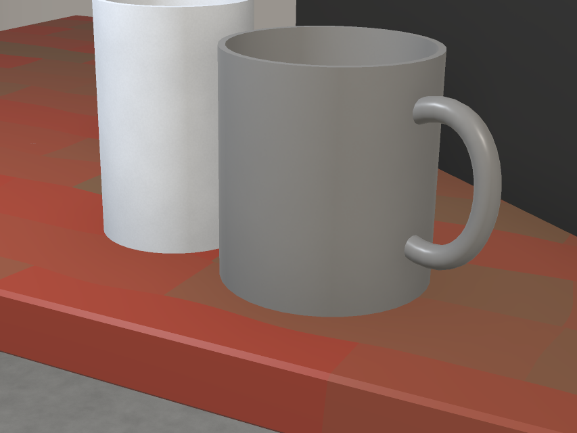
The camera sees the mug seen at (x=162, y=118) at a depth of 0.43 metres.
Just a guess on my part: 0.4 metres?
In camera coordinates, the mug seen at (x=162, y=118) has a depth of 0.43 metres.
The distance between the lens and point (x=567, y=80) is 0.47 metres.
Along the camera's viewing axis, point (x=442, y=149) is 0.57 metres out.
